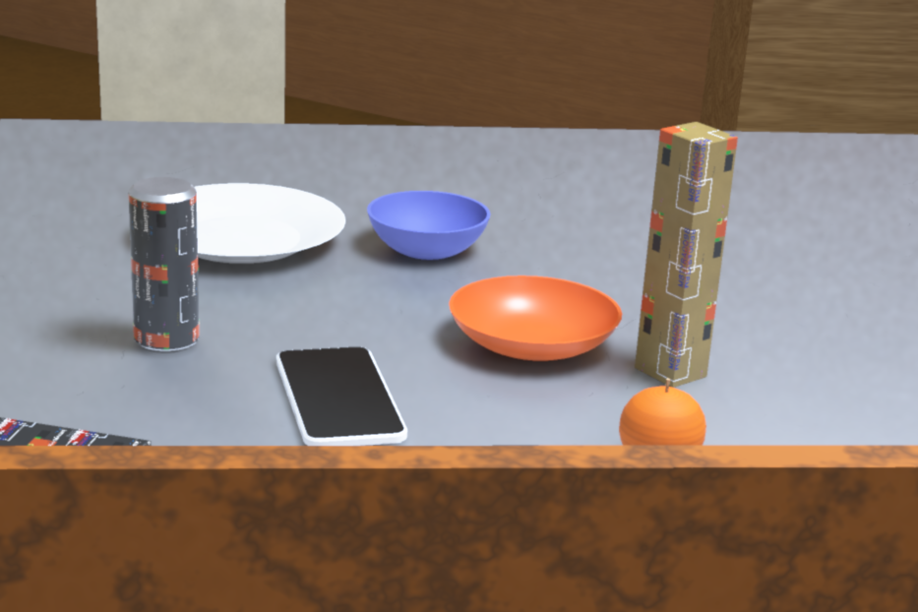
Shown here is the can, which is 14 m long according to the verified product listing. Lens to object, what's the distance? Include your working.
14 m can't be right, so I'll go by the picture.
True size ~ 14.0 cm
Edge pixels: (161, 177), (166, 352)
Size in pixels = sqrt((166 - 161)**2 + (352 - 177)**2) = 175 px
Focal length ~ 1710 px
Depth = focal length * true size / size in pixels = 1710 * 14.0 / 175 = 136.8 cm
